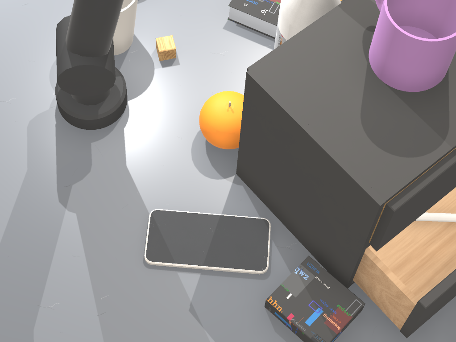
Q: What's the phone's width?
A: 7.5cm.
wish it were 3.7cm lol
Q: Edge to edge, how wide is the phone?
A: 7.5cm.
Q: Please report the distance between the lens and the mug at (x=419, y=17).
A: 108cm.
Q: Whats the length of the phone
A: 15.6cm.
